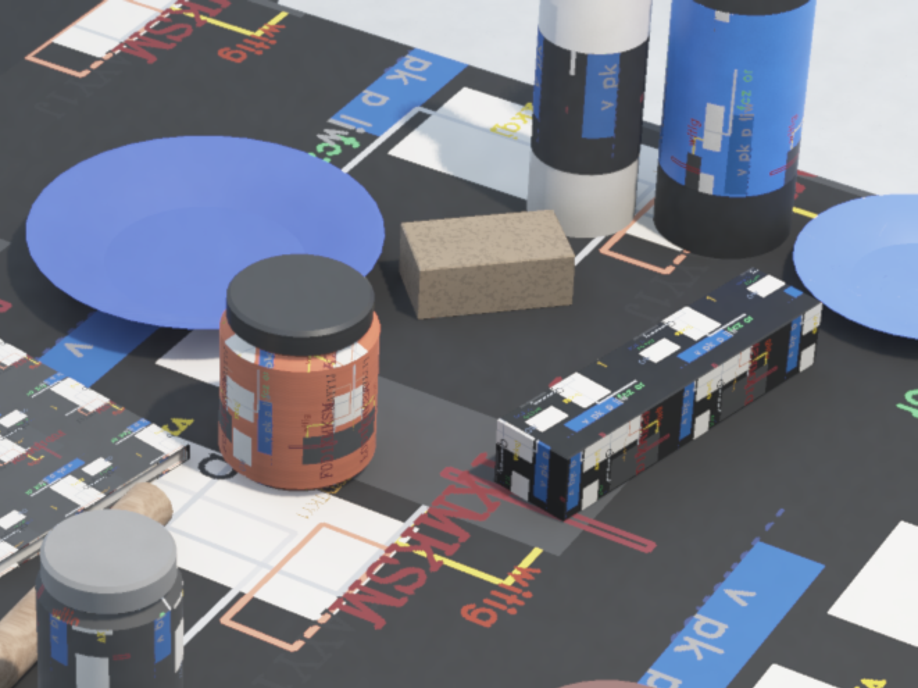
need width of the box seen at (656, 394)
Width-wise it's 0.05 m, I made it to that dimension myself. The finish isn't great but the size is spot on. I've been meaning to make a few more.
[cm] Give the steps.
Real span: about 5.0 cm (as stated)
There's nothing to calculate: the width is 5.0 cm.
